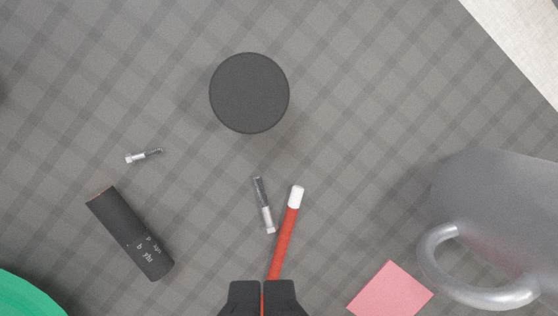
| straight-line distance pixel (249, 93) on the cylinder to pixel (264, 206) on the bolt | 87 millimeters |
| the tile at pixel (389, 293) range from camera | 240 millimeters |
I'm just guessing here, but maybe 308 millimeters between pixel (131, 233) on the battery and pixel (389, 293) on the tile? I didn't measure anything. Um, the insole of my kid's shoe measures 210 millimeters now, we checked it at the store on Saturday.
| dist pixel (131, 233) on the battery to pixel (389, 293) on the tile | 190 millimeters |
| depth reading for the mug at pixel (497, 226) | 167 millimeters |
